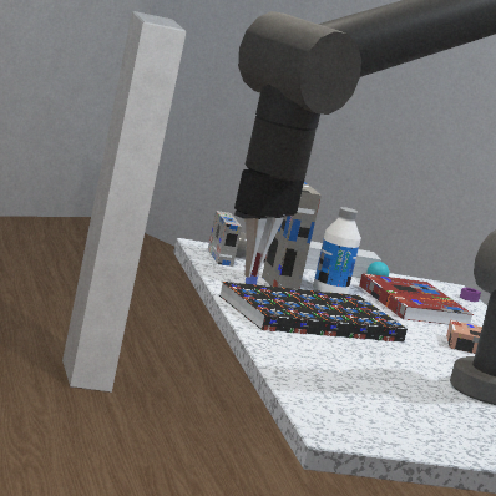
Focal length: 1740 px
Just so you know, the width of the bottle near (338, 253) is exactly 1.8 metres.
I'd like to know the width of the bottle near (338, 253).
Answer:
That 1.8 metres doesn't fit this picture. I'd estimate 0.06 metres.
